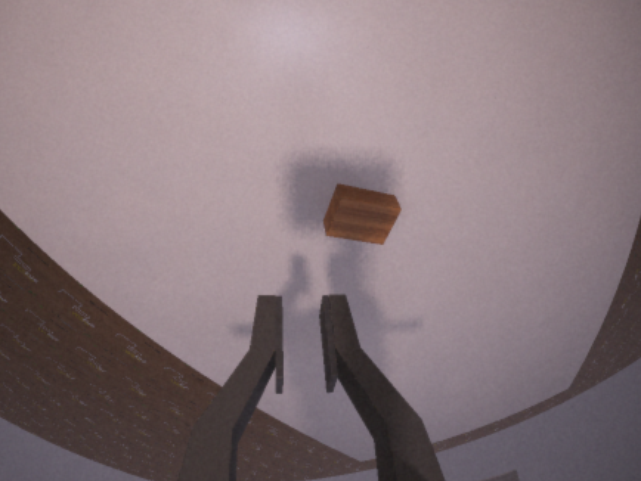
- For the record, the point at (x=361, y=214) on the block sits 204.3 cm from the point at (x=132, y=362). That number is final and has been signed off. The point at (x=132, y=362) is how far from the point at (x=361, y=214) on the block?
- 204.3 cm
